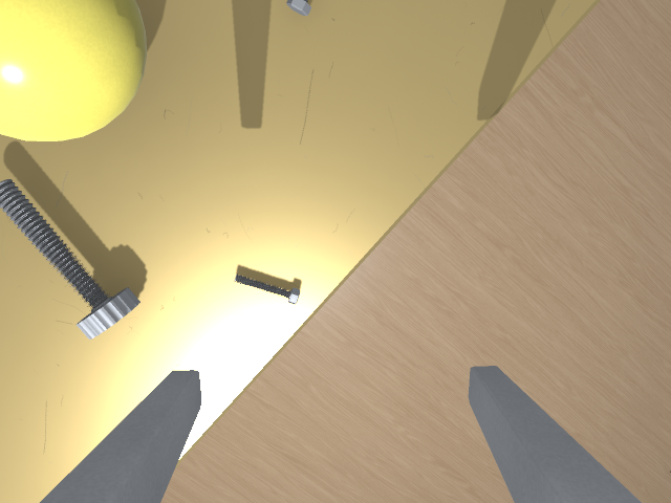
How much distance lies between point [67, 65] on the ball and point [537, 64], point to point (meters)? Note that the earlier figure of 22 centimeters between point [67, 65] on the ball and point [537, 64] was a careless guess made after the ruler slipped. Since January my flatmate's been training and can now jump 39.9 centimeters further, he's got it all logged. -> 0.165
